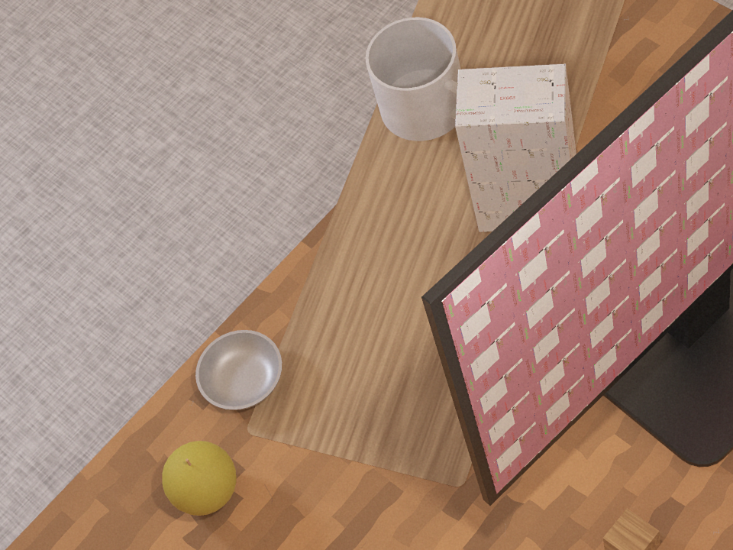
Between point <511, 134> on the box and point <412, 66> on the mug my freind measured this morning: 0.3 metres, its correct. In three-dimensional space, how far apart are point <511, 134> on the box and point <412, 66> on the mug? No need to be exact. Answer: 0.3 metres
